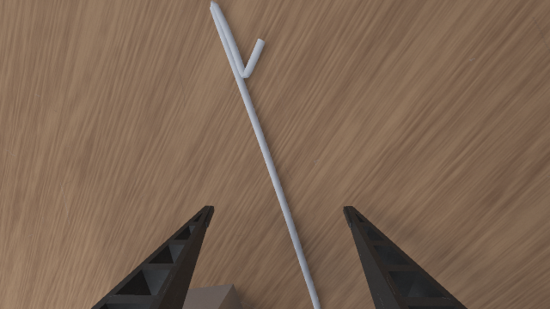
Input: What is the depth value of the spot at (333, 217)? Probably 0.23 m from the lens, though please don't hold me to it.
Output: 0.168 m
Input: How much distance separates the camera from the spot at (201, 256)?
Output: 0.209 m
